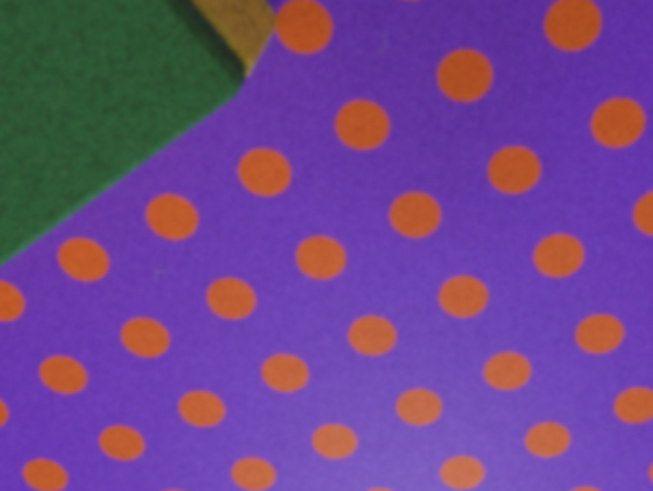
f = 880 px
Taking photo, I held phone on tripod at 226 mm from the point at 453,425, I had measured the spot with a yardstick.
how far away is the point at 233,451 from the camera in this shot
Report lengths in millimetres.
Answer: around 237 mm
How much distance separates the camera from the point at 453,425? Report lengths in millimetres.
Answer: 226 mm
